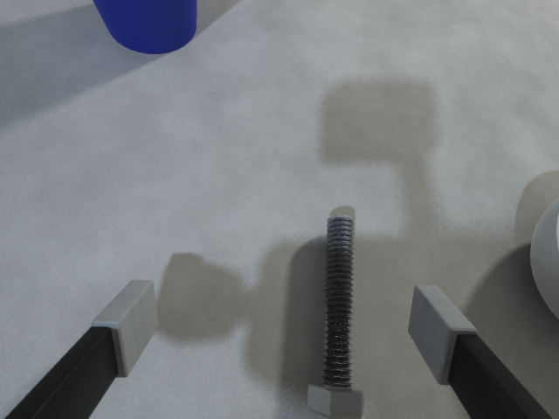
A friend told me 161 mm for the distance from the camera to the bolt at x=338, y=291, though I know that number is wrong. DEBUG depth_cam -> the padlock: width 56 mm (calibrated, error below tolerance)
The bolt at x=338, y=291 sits 120 mm from the camera.
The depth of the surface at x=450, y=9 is 222 mm.
